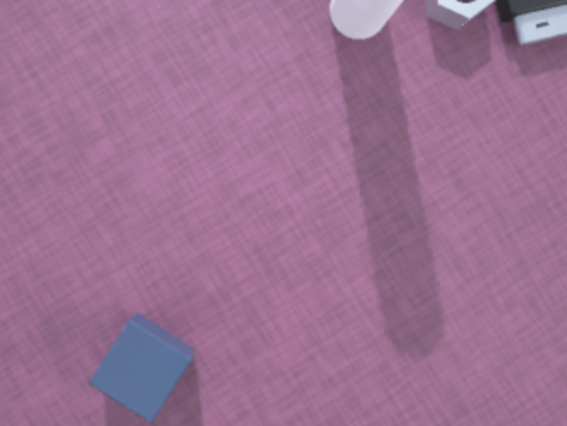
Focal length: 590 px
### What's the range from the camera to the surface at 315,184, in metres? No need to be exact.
0.2

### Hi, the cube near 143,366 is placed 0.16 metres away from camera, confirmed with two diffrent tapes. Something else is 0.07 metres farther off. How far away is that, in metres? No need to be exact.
0.23

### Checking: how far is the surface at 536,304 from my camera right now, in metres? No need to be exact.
0.2

